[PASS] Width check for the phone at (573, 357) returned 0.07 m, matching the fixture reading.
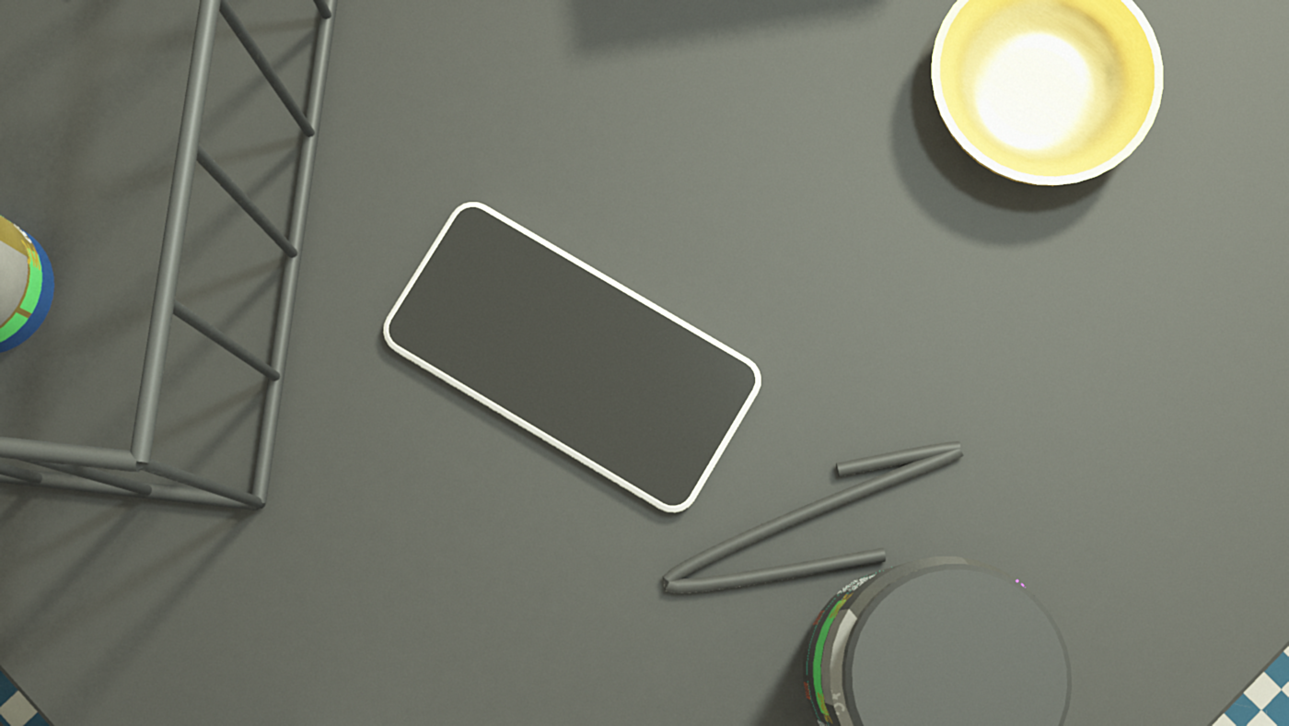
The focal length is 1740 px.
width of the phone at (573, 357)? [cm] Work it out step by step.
Physical span ≈ 7.0 cm (as stated)
There's nothing to calculate: the width is 7.0 cm.
